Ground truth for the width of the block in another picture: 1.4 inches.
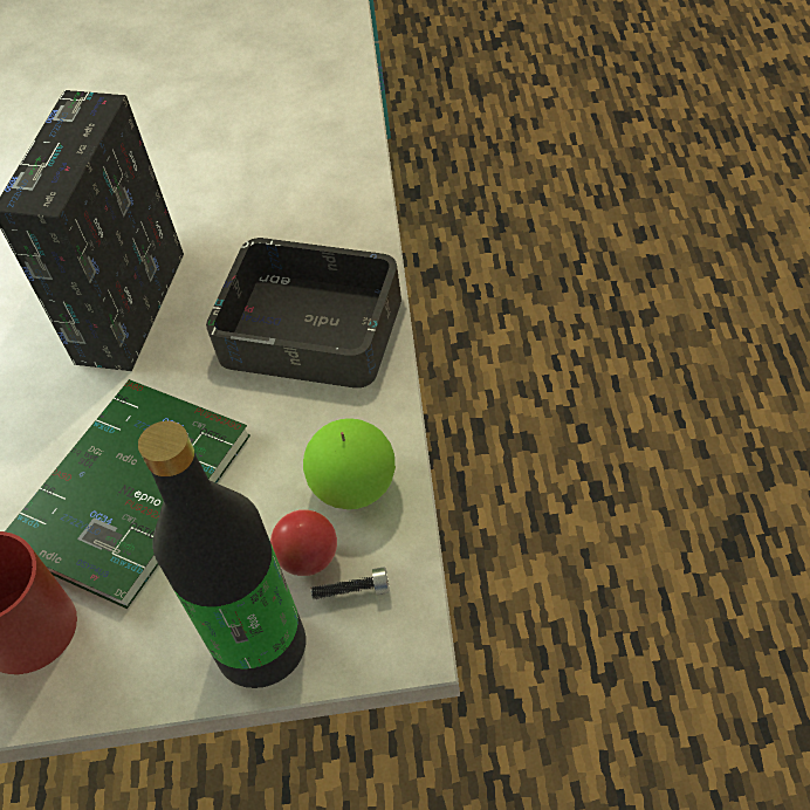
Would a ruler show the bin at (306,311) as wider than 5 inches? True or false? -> True
